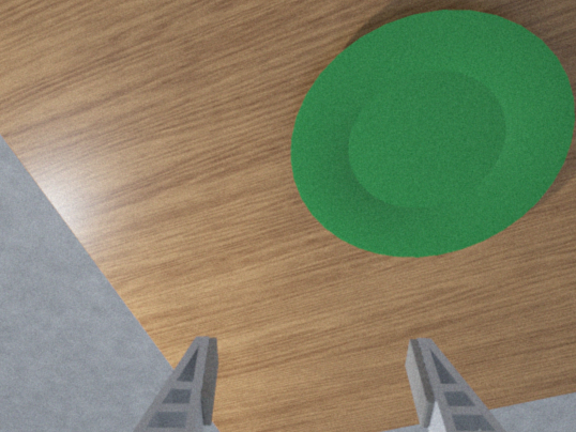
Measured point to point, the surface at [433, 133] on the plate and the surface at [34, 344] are 183.6 cm apart.
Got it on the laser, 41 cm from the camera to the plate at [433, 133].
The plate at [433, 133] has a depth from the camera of 41 cm.
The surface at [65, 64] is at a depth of 38 cm.
